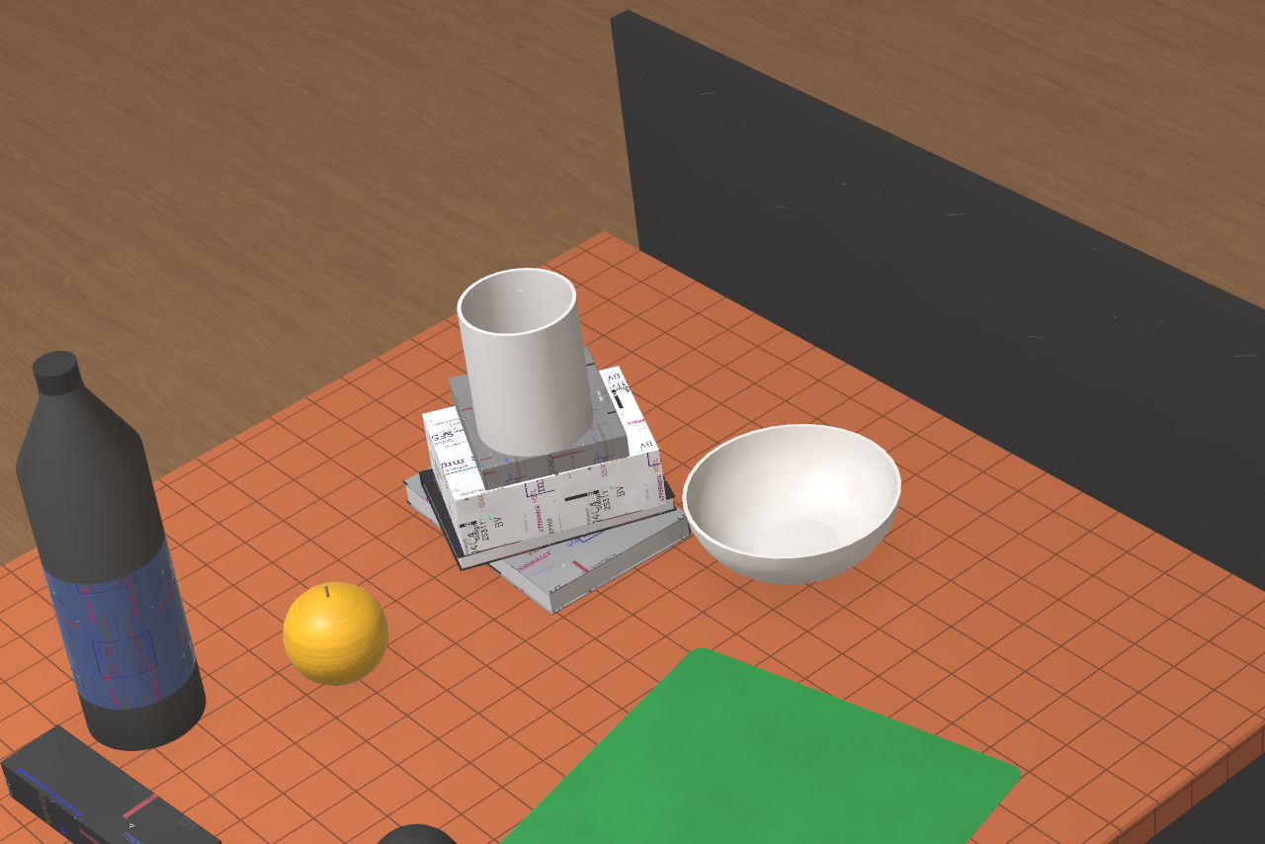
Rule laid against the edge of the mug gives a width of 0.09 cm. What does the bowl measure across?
~0.16 m
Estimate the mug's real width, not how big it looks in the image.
About 0.09 m, going by the photo. Is 0.09 cm a typo?
